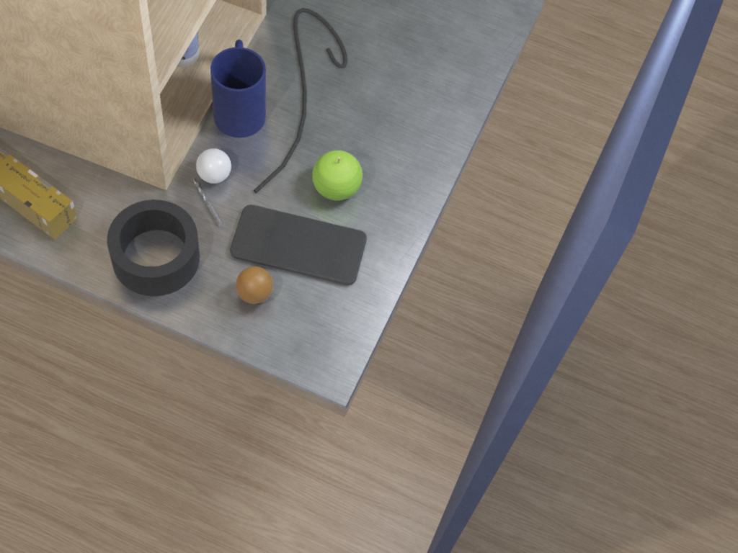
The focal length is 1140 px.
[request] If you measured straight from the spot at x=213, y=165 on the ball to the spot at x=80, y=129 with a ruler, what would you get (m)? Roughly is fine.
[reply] 0.16 m
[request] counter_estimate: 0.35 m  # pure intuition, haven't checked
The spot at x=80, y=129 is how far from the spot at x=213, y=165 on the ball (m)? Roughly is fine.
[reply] 0.16 m
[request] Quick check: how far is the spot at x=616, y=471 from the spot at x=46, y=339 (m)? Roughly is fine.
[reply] 1.09 m
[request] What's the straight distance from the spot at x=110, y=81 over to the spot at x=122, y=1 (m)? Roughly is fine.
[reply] 0.15 m
